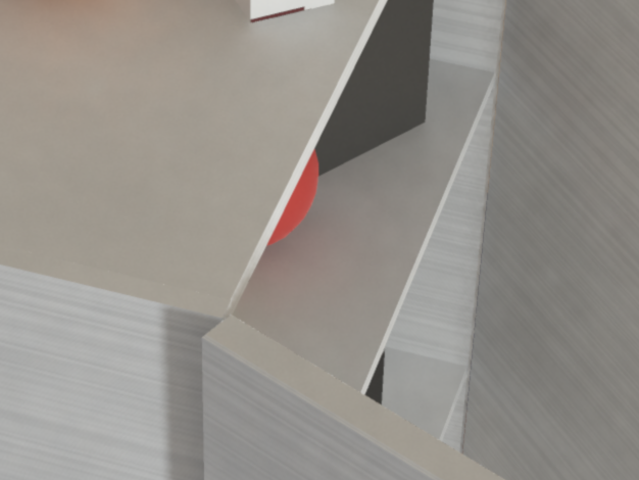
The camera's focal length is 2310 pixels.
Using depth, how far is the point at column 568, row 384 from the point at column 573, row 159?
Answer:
It's about 14 centimeters.
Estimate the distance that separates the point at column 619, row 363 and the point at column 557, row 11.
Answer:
Looks like 19 centimeters.
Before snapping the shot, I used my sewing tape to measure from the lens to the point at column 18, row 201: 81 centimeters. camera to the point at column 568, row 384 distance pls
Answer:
It's 128 centimeters away.
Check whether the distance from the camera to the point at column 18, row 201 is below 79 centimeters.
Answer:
No
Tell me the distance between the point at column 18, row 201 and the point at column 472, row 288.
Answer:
I get 56 centimeters.
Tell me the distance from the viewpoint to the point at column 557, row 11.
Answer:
116 centimeters.
